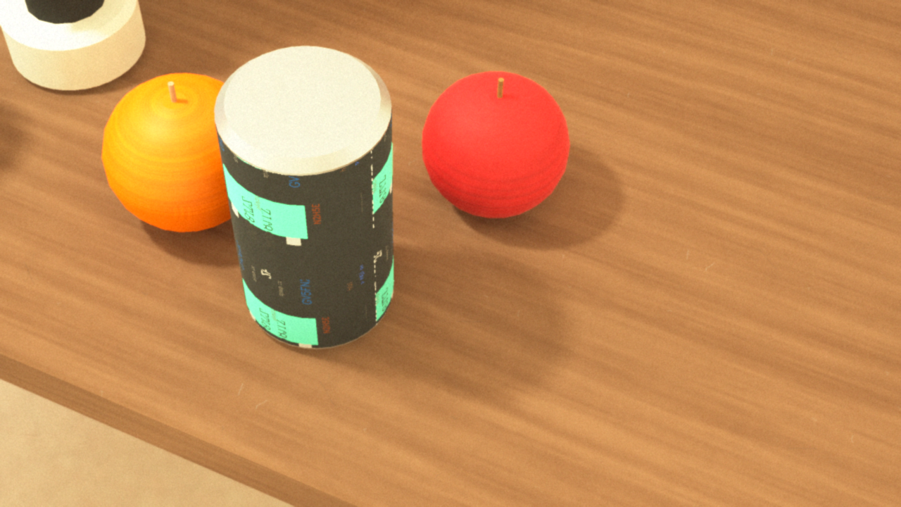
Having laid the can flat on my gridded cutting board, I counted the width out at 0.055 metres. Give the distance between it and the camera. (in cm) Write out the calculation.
Real span = 5.5 cm (from the question)
Endpoints: (228, 198), (392, 196)
Span in pixels = √((392 − 228)² + (198 − 196)²) = 164 px
Focal length ≈ 1250 px
Distance = focal length × real span ÷ span in pixels = 1250 × 5.5 ÷ 164 = 41.9 cm
